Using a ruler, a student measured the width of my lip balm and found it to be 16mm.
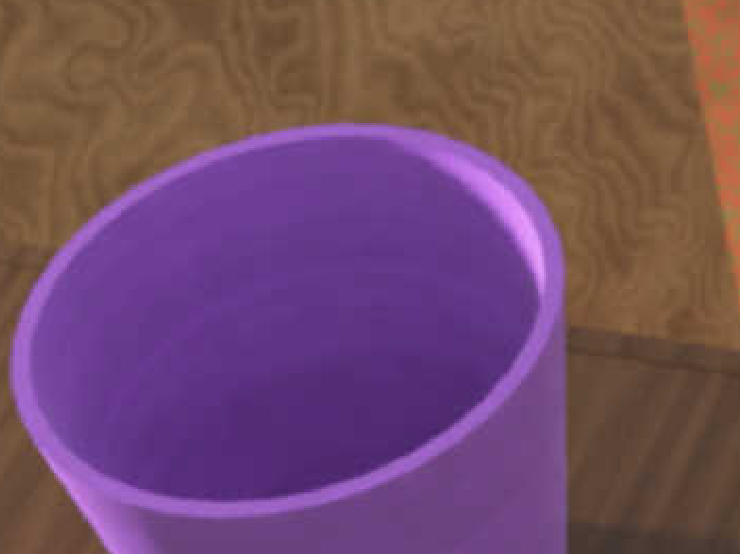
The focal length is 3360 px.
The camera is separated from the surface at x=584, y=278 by 1276mm.
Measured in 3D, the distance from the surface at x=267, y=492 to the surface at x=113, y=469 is 43mm.
